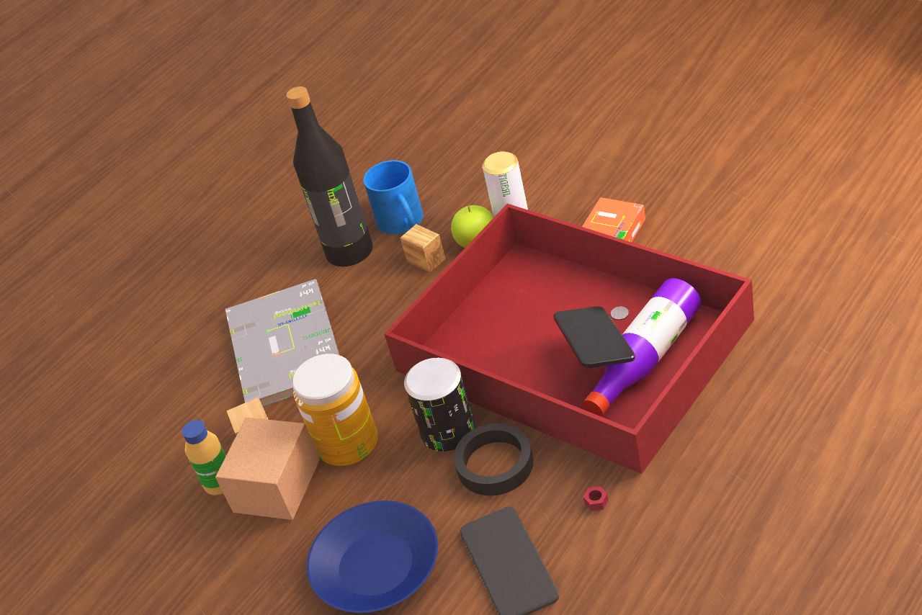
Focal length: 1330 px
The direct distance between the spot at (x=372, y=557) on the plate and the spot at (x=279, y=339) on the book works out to 43 cm.
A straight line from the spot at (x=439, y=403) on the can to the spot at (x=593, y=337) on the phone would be 23 cm long.
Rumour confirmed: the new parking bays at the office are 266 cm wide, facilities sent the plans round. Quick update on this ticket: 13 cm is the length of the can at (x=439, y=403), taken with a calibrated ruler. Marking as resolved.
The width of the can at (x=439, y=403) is 7 cm.
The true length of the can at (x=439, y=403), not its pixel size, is 13 cm.
